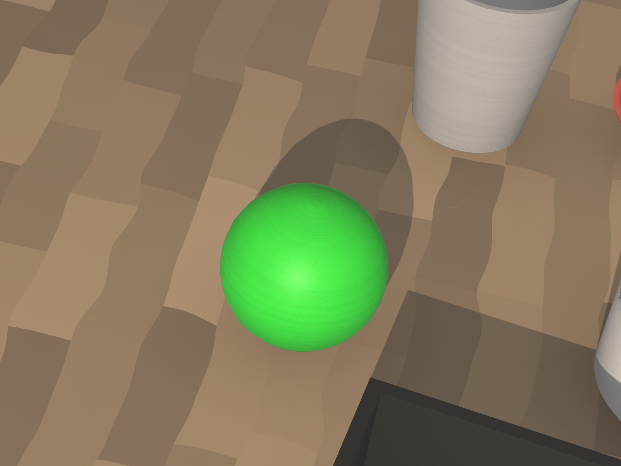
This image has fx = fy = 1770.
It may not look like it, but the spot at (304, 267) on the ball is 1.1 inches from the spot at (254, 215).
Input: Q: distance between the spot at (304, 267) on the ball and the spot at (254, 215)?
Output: 1.1 inches.
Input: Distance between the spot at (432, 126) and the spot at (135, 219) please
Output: About 5.4 inches.
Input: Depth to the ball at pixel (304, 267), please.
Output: About 23.6 inches.
